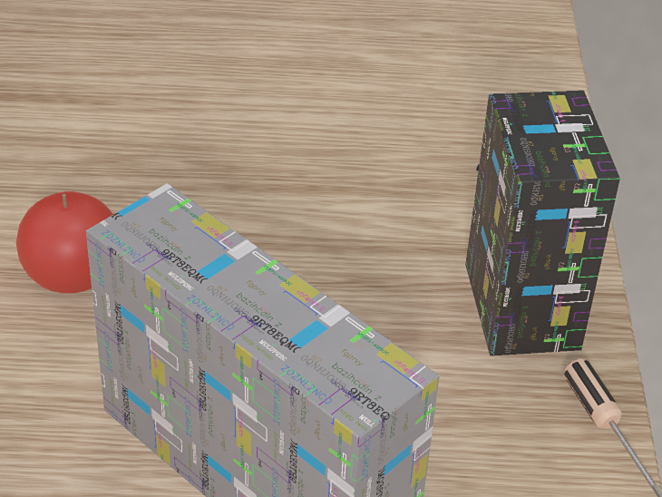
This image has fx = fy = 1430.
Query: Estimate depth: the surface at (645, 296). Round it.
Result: 222cm.
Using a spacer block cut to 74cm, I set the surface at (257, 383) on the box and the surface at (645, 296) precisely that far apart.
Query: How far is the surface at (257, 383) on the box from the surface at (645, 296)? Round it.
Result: 74cm.
